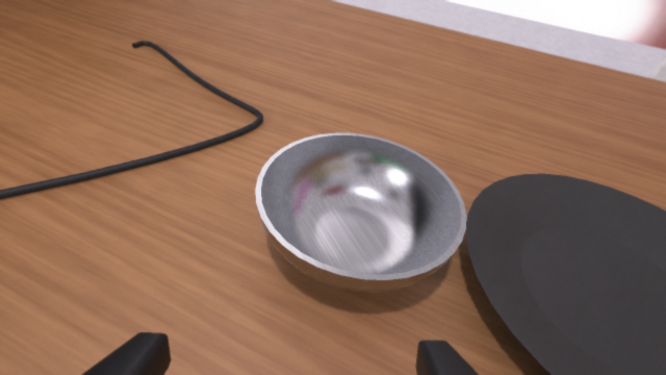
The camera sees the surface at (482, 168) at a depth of 30.9 centimeters.
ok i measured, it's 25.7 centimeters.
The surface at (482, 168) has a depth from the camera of 25.7 centimeters.
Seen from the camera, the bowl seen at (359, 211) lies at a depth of 20.3 centimeters.
